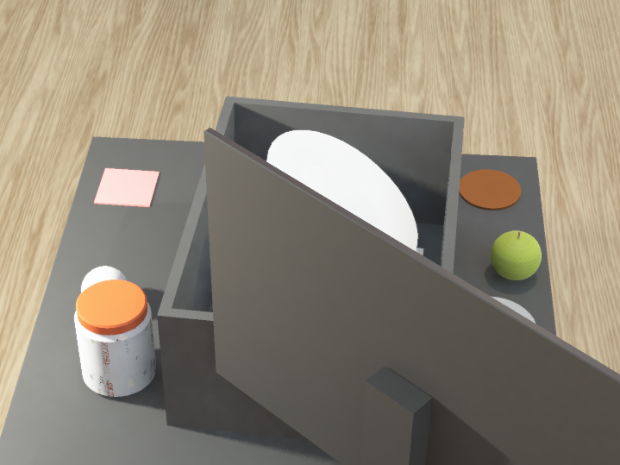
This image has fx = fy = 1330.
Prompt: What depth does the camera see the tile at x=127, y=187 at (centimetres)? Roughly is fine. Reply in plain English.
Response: Depth: 181 centimeters.

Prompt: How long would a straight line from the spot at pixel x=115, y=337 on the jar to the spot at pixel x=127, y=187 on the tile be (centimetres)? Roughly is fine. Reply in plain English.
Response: Straight line: 39 centimeters.

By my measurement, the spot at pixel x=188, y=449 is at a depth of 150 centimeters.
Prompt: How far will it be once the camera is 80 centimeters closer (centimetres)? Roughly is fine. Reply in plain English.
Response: That would be 70 centimeters.

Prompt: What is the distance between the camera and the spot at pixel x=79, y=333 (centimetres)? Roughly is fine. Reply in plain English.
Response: It's 151 centimeters away.

